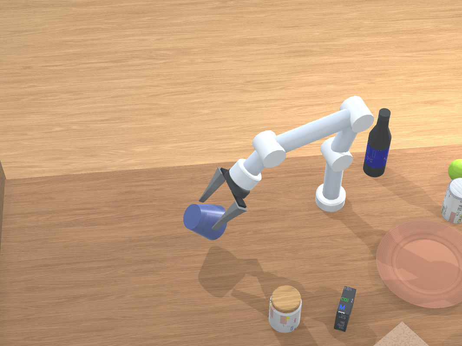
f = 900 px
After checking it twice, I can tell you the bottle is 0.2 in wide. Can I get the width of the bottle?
I think there's been a mix-up: it looks like 0.2 ft, not 0.2 in.

